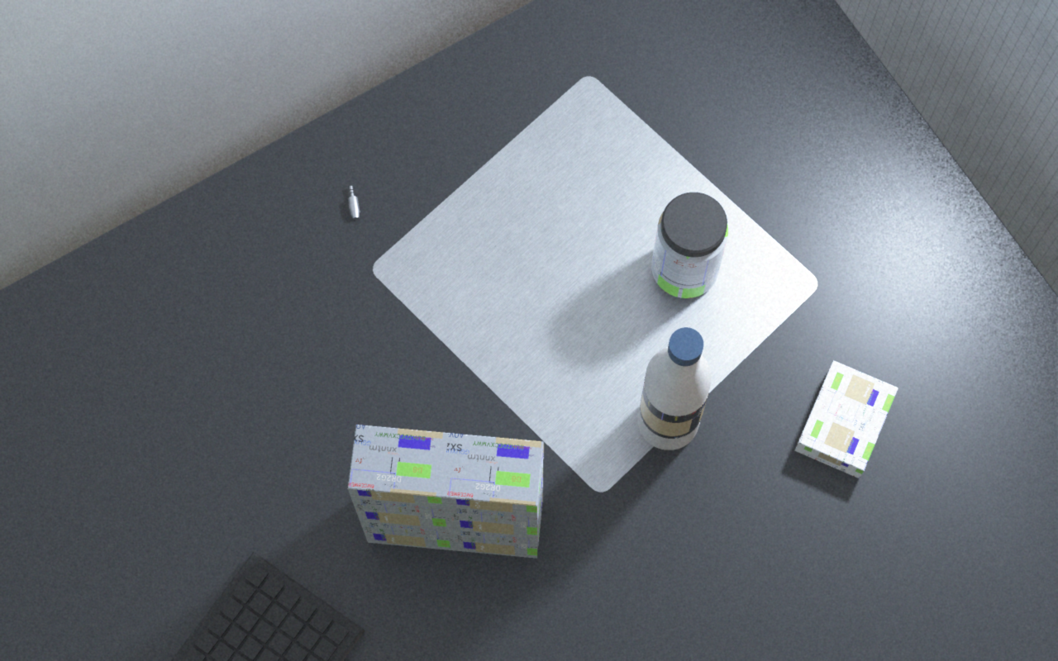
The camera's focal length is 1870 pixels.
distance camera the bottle 5.5 feet from the camera.
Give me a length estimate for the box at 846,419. I make the box at 846,419 about 0.3 feet.
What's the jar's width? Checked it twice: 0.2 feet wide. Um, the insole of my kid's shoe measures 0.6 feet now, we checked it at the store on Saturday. From what you told me, 0.2 feet.
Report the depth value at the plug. The camera is 5.7 feet from the plug.
